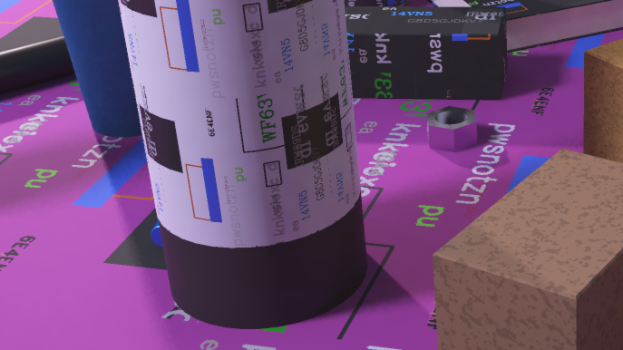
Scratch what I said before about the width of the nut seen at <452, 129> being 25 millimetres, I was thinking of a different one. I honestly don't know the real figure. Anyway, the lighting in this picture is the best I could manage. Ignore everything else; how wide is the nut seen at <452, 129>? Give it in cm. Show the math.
Distance from the camera ≈ 65.4 cm
Edges: (427, 129), (476, 129)
Size in pixels = 476 - 427 = 49 px
Focal length ≈ 1240 px
Actual size = distance from the camera × size in pixels / focal length = 65.4 × 49 / 1240 = 2.6 cm
